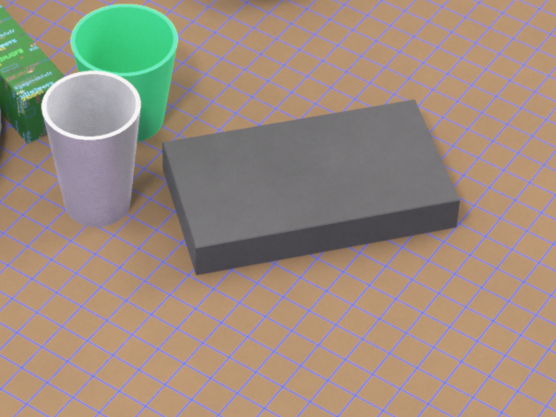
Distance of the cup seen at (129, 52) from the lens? About 149 cm.
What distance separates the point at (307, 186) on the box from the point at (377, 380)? Estimated: 16 cm.
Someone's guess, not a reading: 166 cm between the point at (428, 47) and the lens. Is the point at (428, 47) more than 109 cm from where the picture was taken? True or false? True
